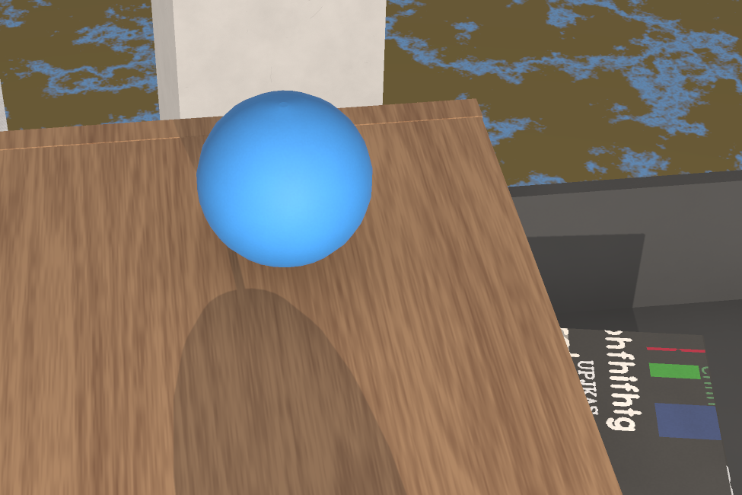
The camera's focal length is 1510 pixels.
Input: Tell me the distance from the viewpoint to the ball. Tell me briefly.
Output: Estimated at 54 cm.
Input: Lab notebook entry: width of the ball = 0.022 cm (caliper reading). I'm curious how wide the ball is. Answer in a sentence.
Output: I think there's been a mix-up: it looks like 6.5 cm, not 0.022 cm.
